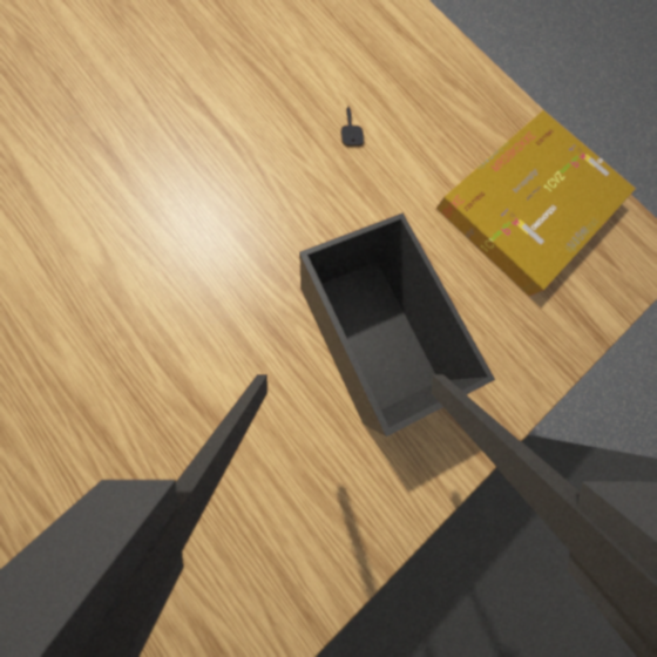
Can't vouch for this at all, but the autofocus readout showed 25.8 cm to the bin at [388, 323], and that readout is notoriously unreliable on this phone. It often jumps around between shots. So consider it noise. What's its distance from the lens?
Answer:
27.2 cm.
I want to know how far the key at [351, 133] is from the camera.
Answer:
31.5 cm.
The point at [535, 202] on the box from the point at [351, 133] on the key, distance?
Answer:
20.4 cm.
